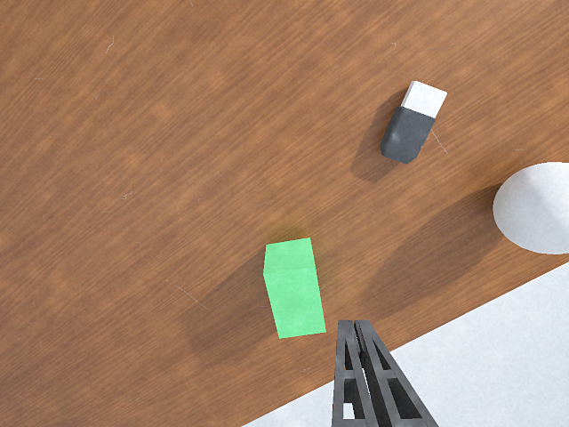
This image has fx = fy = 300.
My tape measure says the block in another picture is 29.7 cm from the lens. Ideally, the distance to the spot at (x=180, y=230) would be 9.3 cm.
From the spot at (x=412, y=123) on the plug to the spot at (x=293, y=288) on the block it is 12.7 cm.
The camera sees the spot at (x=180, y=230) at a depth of 22.1 cm.
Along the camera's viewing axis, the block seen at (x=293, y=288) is 19.5 cm out.
